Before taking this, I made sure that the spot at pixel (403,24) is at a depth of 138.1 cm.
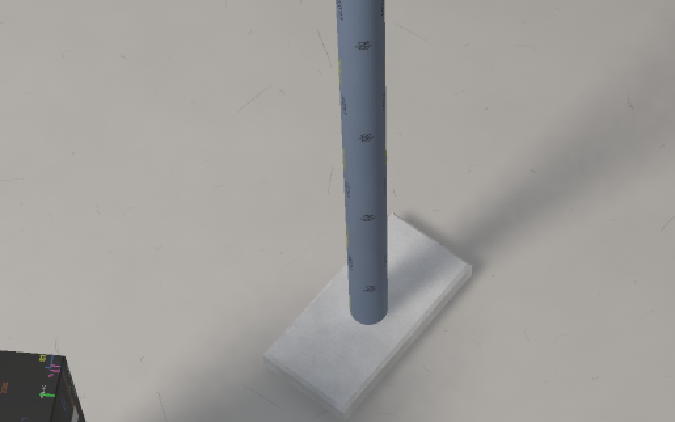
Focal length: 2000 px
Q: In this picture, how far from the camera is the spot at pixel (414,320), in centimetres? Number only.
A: 124.2
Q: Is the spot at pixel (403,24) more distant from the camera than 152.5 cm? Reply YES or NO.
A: NO
